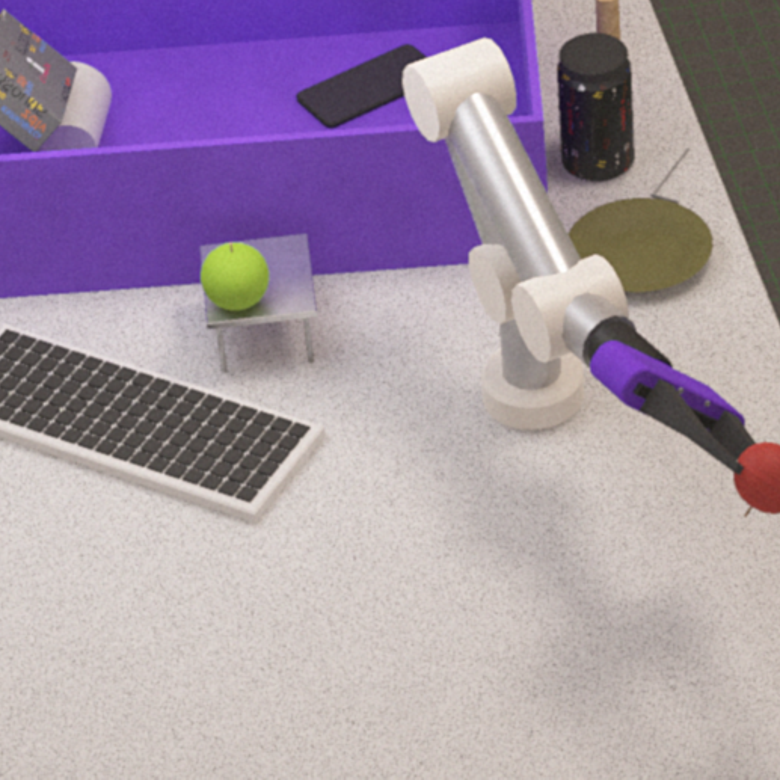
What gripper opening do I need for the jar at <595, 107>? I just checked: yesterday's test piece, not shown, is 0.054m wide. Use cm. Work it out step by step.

Depth ≈ 376.9 cm
Opposite edges: (558, 109), (633, 106)
Apparent size = √((633 − 558)² + (109 − 106)²) = 75 px
Focal length ≈ 3820 px
True size = depth × apparent size ÷ focal length = 376.9 × 75 ÷ 3820 = 7.4 cm
